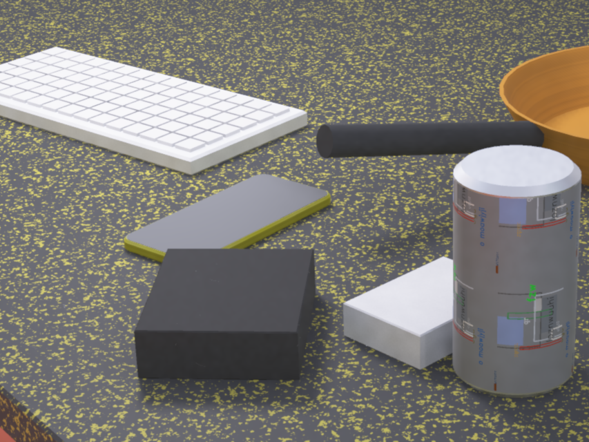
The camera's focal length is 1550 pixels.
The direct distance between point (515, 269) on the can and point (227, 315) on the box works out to 16.8 cm.
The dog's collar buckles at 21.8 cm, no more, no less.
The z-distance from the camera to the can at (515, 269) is 79.2 cm.
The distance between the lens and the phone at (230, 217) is 104.3 cm.
